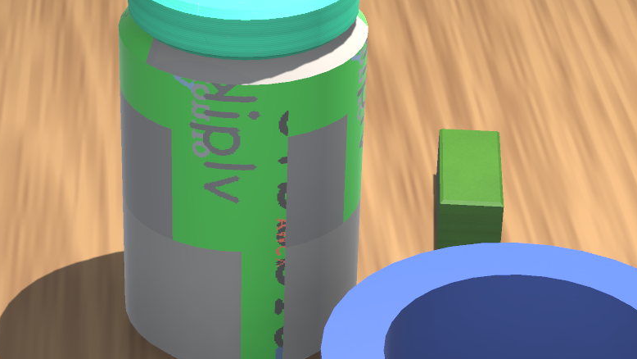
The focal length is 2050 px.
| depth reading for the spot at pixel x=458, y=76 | 76.8 centimetres |
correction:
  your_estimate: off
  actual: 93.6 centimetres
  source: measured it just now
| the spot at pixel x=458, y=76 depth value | 93.6 centimetres |
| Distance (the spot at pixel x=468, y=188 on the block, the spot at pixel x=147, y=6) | 18.4 centimetres |
